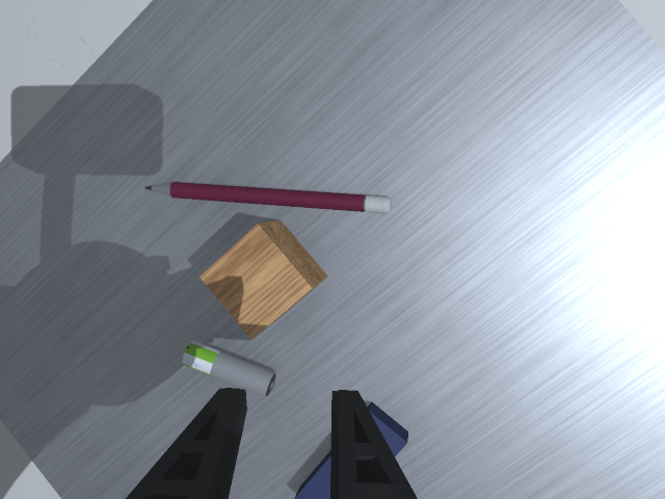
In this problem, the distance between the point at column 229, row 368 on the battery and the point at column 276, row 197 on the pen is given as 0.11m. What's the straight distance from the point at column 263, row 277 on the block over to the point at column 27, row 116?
Straight line: 0.208m.
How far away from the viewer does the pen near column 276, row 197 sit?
0.32m.
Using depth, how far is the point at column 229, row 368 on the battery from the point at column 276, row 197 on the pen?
I'll go with the given 0.11m.
